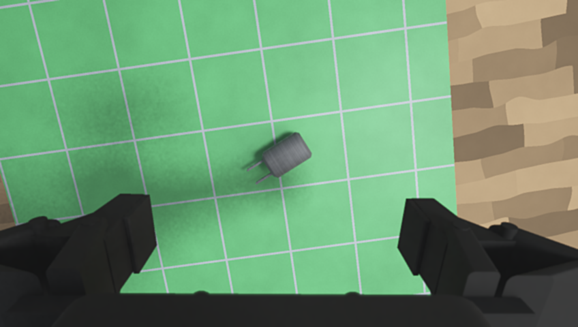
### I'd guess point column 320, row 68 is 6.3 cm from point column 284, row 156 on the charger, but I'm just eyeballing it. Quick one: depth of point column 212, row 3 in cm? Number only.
24.2

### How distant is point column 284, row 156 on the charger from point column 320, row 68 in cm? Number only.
7.8

